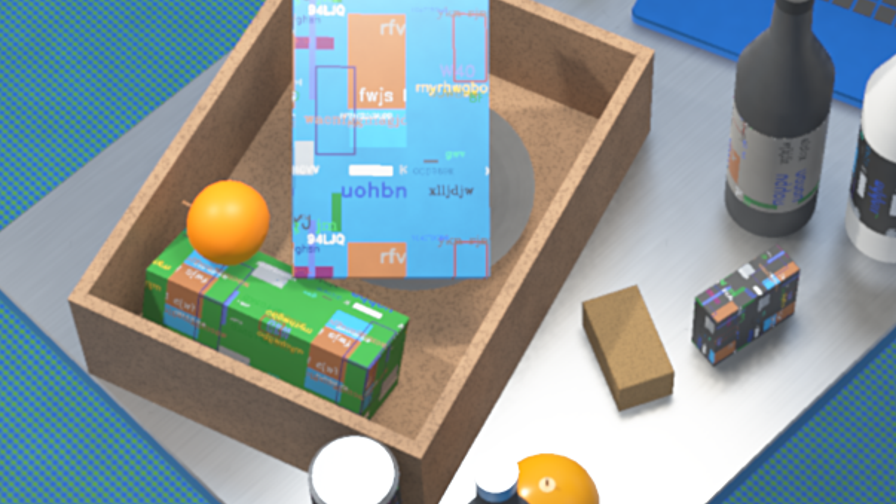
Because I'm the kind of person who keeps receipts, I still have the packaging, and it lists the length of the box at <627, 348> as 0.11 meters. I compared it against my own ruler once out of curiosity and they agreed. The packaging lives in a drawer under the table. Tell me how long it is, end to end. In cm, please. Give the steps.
Actual size = 11.0 cm (from the question)
There's nothing to calculate: the length is 11.0 cm.
